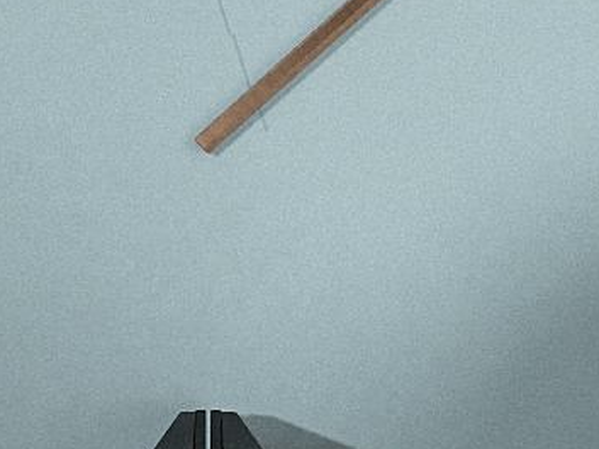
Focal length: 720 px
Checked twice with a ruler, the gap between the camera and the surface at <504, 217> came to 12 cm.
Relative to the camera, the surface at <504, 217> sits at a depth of 12 cm.
